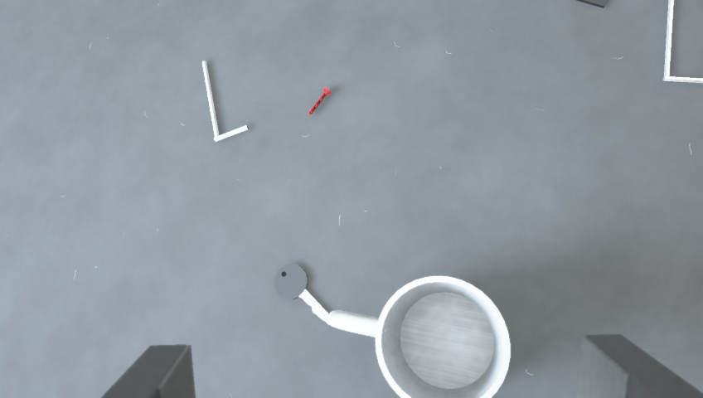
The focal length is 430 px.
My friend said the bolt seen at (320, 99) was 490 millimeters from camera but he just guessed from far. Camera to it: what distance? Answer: roughly 359 millimeters
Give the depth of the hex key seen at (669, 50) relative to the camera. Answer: roughly 301 millimeters
